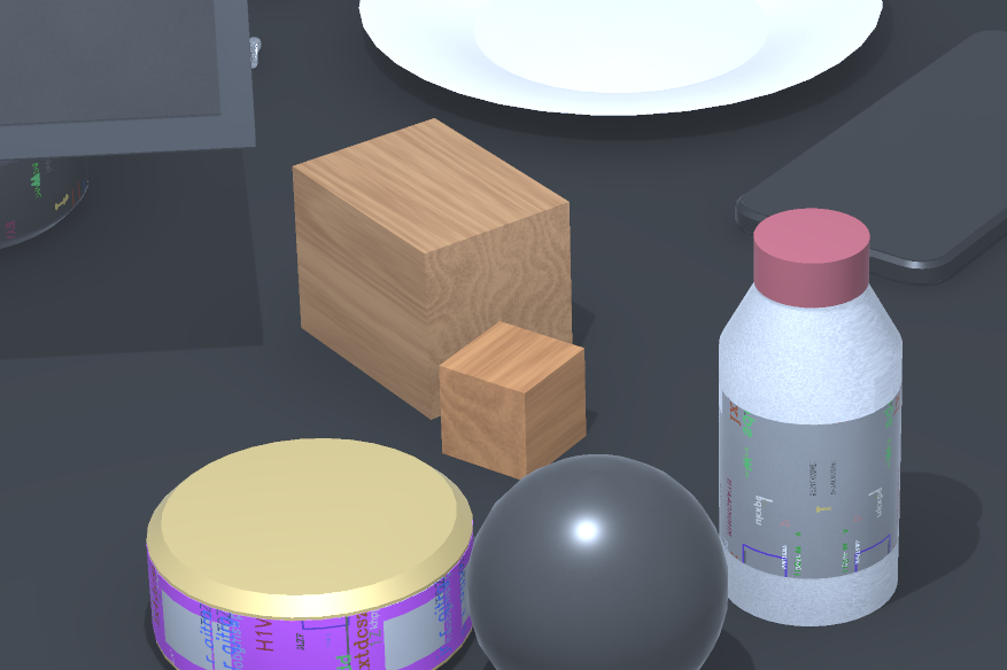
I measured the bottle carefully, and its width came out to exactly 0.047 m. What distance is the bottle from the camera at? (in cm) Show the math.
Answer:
Real size = 4.7 cm (from the question)
Edge pixels: (719, 417), (900, 417)
Size in the image = 900 - 719 = 181 px
Focal length ~ 4280 px
Depth = focal length * real size / size in the image = 4280 * 4.7 / 181 = 111.1 cm
